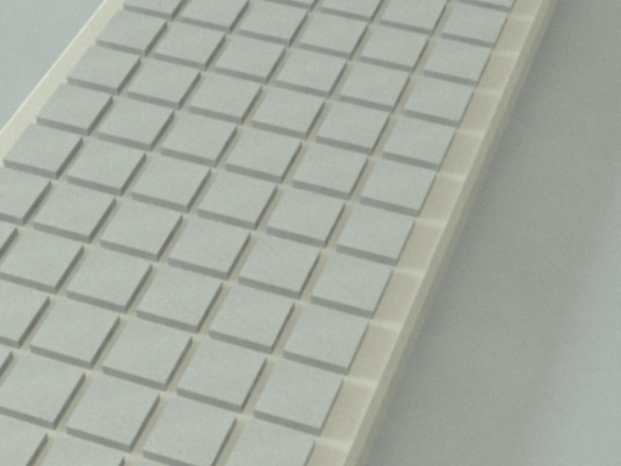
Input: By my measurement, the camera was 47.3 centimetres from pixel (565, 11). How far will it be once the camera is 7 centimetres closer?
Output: 40.3 centimetres.
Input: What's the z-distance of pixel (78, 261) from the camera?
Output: 36.8 centimetres.
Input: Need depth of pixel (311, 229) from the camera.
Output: 37.2 centimetres.
